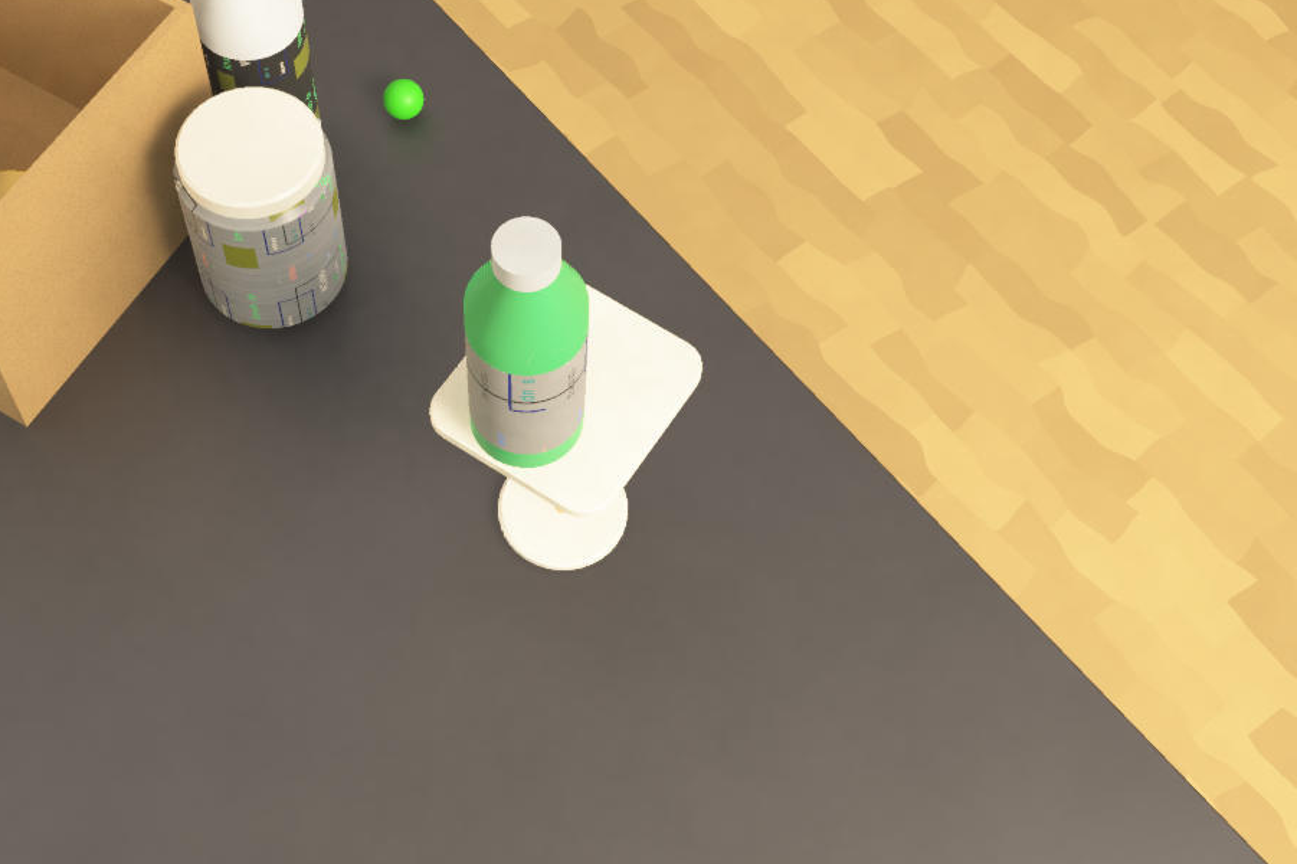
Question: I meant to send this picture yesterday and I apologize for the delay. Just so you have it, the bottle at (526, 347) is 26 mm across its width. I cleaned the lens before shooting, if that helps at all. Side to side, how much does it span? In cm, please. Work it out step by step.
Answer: Real size: about 2.6 cm (as stated)
There's nothing to calculate: the width is 2.6 cm.
